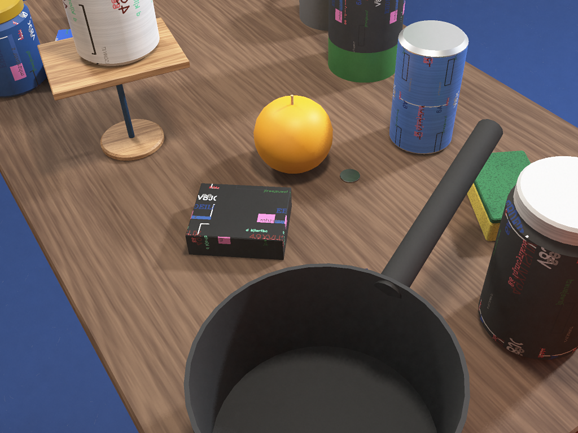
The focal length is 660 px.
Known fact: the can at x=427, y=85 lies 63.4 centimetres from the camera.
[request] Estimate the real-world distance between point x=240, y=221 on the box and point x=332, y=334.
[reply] Around 14.4 centimetres
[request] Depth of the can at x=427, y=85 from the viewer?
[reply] 63.4 centimetres
